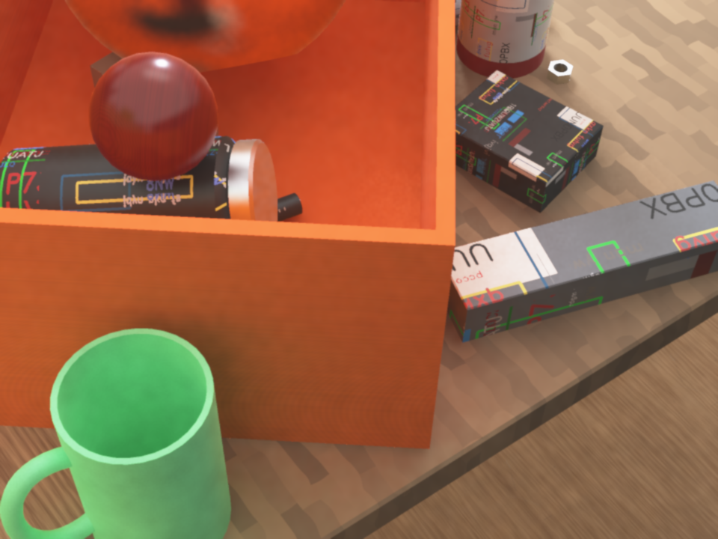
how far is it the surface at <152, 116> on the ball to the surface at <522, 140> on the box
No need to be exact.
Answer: The 3D distance between the surface at <152, 116> on the ball and the surface at <522, 140> on the box comes to 11in.
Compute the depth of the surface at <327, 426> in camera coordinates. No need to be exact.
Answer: The range from the camera to the surface at <327, 426> is 24in.
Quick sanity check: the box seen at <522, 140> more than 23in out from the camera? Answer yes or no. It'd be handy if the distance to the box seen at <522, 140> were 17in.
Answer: Yes.
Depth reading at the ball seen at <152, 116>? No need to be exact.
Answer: The distance between the lens and the ball seen at <152, 116> is 22in.
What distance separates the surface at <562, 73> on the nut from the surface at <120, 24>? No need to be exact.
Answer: The surface at <562, 73> on the nut and the surface at <120, 24> are 13in apart.
